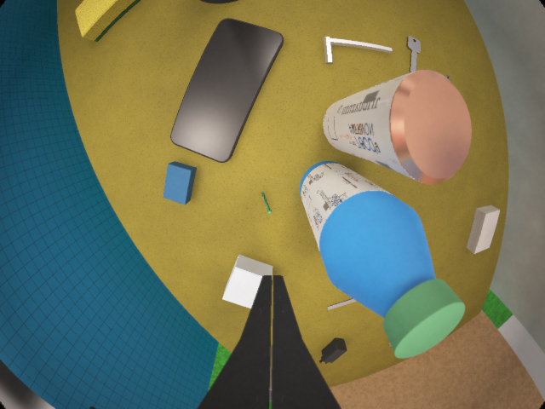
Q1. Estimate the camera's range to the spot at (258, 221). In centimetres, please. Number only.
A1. 22.7

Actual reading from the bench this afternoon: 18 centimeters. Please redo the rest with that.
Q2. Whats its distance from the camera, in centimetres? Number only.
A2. 18

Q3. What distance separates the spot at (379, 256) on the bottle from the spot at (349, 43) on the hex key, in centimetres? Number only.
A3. 15.8

